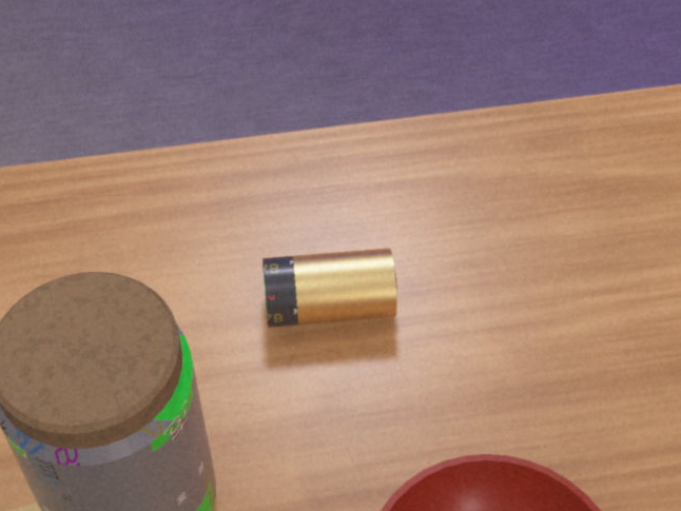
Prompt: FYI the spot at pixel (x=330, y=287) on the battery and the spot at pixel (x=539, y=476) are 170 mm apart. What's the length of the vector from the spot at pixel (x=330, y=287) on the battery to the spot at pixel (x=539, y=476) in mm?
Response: 170 mm

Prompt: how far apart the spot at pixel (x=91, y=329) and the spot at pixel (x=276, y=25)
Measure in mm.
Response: About 2137 mm

